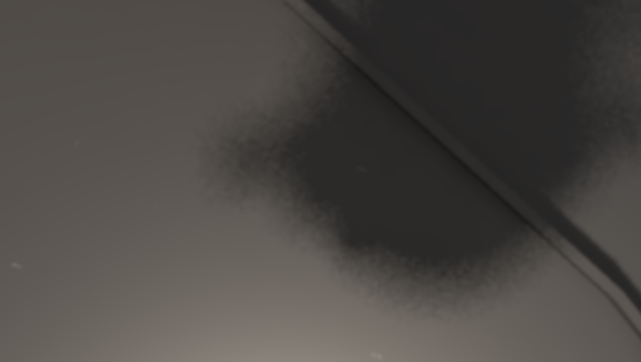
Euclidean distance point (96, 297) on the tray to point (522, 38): 12 cm
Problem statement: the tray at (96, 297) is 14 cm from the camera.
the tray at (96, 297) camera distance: 14 cm
